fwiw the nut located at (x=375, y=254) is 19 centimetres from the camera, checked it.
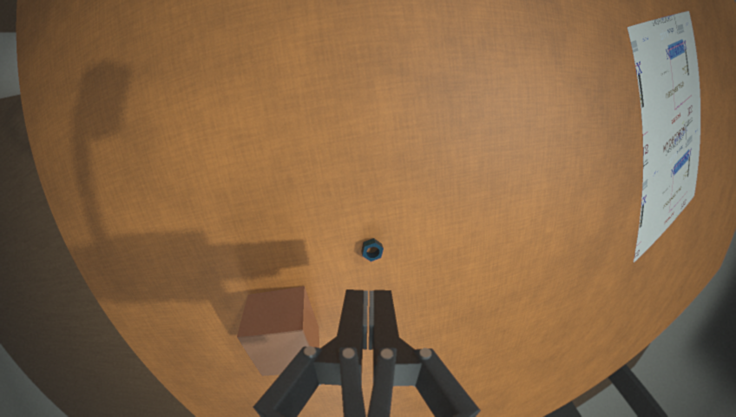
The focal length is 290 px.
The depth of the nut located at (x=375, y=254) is 19 centimetres.
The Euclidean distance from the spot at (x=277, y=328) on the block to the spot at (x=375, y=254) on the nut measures 7.9 centimetres.
